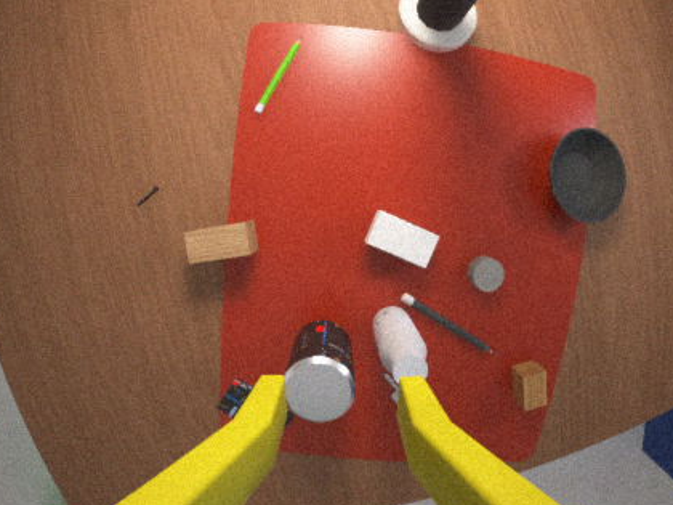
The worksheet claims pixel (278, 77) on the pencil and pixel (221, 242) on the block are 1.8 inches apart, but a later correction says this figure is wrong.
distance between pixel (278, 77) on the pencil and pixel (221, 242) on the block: 7.4 inches
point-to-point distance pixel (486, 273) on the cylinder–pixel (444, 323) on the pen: 2.9 inches
